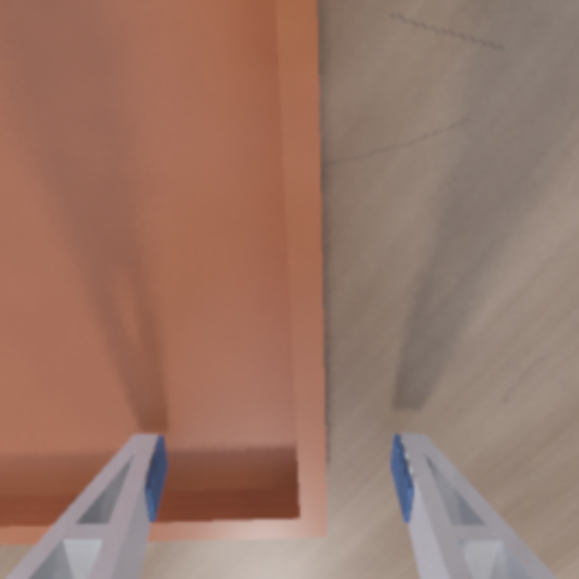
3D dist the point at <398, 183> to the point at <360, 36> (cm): 2.1
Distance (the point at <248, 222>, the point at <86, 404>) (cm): 4.6
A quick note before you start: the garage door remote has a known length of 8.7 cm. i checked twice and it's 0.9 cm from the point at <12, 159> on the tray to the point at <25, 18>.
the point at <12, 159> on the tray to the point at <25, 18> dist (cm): 0.9
